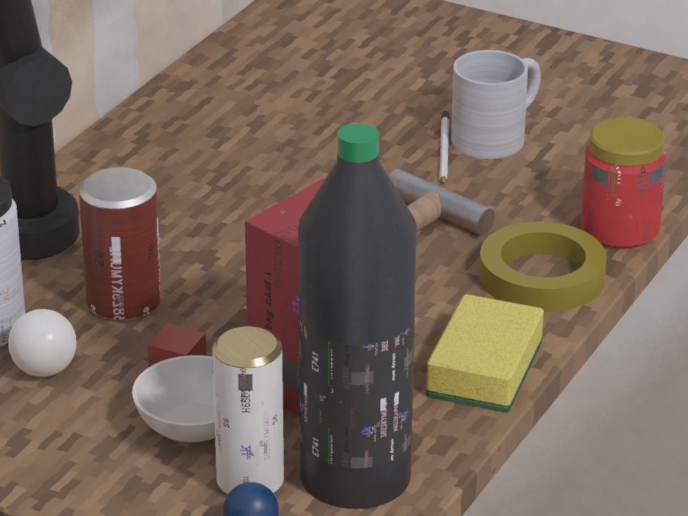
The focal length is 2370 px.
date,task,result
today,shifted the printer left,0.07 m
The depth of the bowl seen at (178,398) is 1.96 m.
